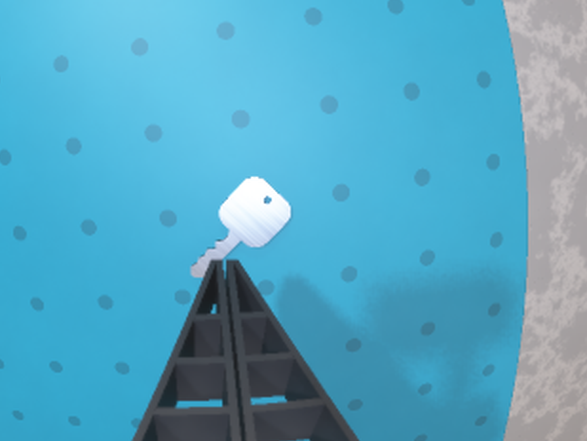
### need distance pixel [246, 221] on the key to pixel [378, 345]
10 centimeters or so.

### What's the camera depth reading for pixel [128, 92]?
18 centimeters.

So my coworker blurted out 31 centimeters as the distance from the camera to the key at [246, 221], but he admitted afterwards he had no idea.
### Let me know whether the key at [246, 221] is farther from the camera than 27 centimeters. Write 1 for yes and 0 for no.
0

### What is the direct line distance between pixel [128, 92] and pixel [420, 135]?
I'd say 14 centimeters.

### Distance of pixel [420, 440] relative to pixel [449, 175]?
Estimated: 16 centimeters.

